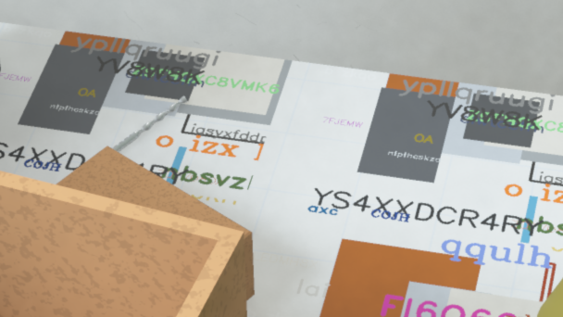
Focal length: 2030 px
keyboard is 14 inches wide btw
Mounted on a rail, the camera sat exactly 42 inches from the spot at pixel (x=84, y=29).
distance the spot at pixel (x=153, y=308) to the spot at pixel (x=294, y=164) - 6 inches.
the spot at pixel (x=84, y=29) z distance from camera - 42 inches.
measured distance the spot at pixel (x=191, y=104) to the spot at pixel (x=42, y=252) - 7 inches.
